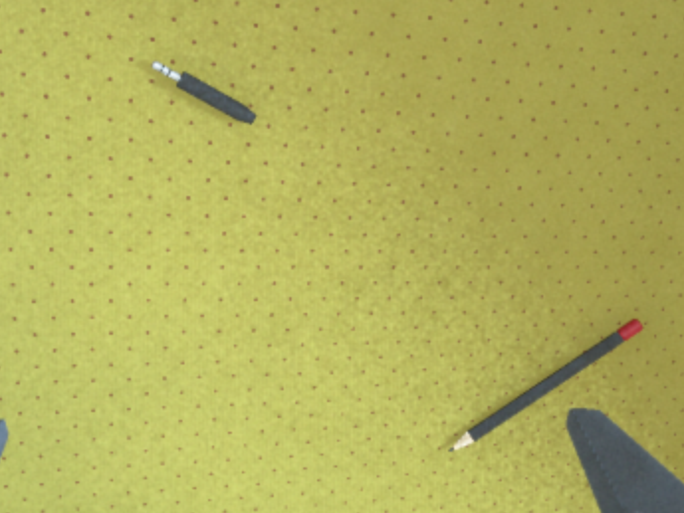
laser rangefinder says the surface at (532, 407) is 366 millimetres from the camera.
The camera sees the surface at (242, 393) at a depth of 323 millimetres.
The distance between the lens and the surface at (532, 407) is 366 millimetres.
